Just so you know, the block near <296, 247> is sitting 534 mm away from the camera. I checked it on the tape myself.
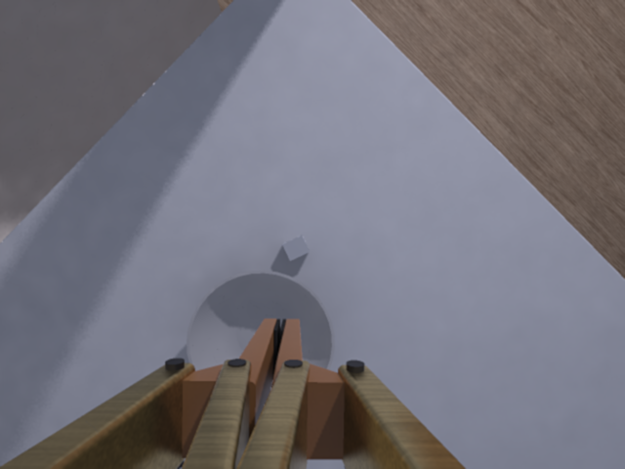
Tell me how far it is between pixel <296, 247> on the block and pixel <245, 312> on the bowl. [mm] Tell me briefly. 121 mm
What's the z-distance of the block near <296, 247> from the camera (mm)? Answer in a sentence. That's 534 mm.
